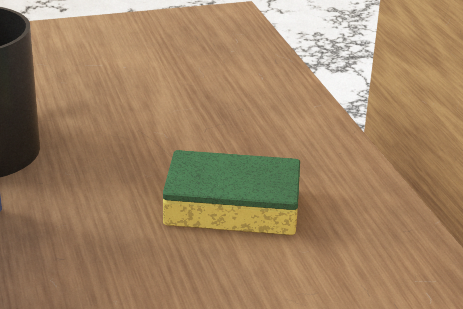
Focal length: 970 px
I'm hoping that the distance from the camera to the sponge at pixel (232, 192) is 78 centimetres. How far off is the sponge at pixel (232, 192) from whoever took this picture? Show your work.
Physical size ≈ 8.9 cm
Edges: (163, 187), (298, 197)
Size in the image = √((298 − 163)² + (197 − 187)²) = 135 px
Distance = focal length × physical size / size in the image = 970 × 8.9 / 135 = 63.9 cm
